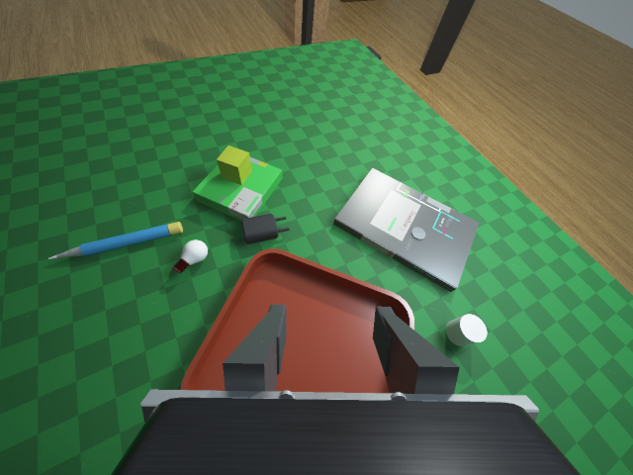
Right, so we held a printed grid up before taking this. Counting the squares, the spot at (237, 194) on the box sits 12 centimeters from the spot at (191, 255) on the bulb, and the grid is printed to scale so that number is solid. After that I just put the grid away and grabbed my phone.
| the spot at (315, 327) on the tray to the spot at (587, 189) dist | 228 centimeters. |
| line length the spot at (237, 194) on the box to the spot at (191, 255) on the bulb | 12 centimeters. |
